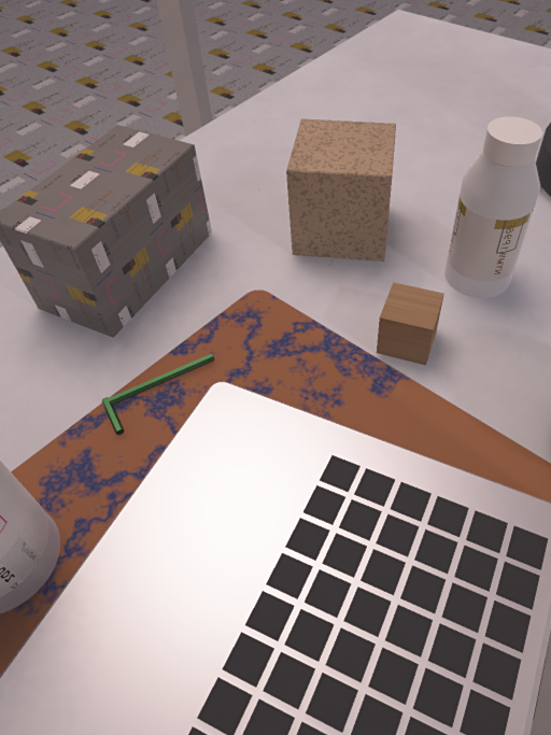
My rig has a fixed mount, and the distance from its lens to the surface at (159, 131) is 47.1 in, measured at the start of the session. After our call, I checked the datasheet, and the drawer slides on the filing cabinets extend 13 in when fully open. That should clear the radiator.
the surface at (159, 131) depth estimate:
47.1 in
